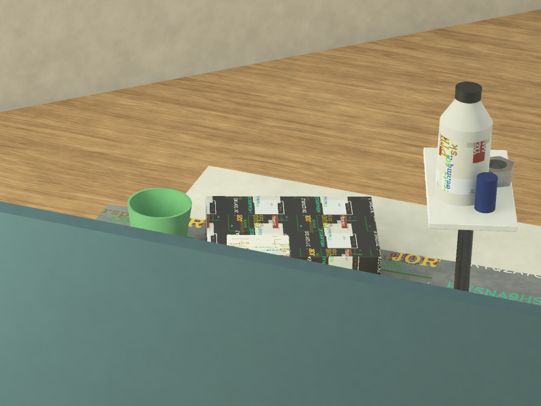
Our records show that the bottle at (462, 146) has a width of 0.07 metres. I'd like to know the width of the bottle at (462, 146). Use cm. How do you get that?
Real size = 7.0 cm, as given
So the width is 7.0 cm.
